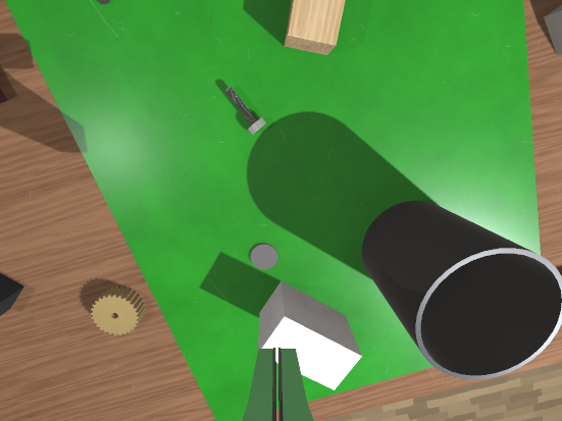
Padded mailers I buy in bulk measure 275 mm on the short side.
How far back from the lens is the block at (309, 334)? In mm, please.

About 243 mm.

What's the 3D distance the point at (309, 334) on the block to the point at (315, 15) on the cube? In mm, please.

~223 mm

